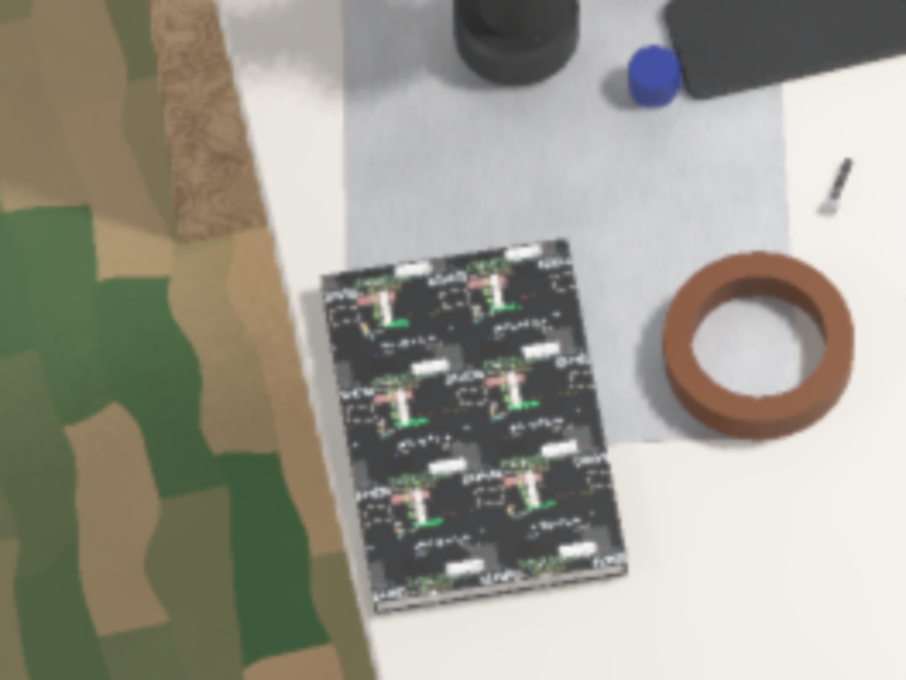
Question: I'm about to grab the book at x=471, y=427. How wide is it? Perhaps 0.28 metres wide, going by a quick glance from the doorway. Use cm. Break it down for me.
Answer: Depth ≈ 381.5 cm
Edge pixels: (347, 446), (594, 405)
Span in pixels = √((594 - 347)² + (446 - 405)²) = 250 px
Focal length ≈ 6840 px
Real span = depth · span in pixels / focal length = 381.5 · 250 / 6840 = 13.9 cm
